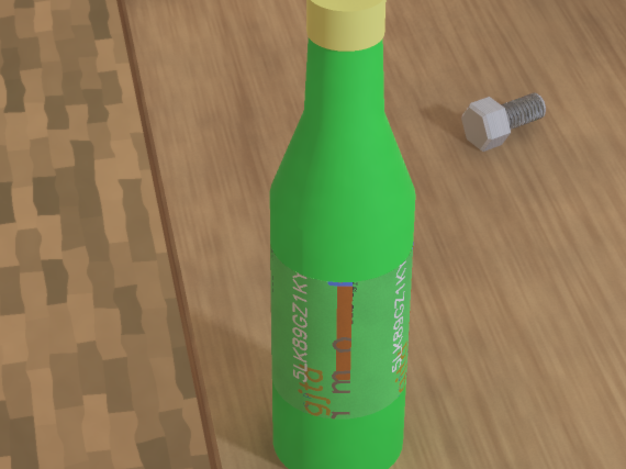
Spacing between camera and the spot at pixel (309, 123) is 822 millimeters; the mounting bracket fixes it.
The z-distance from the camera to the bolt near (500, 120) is 1179 millimeters.
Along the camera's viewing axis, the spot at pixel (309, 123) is 822 millimeters out.
